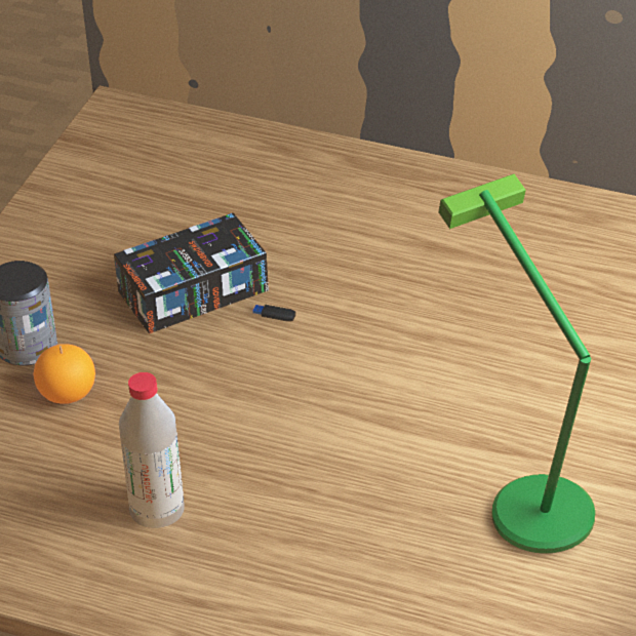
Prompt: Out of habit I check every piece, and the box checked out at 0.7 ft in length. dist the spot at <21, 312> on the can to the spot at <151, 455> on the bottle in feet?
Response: 1.2 ft

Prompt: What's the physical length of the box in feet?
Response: 0.7 ft

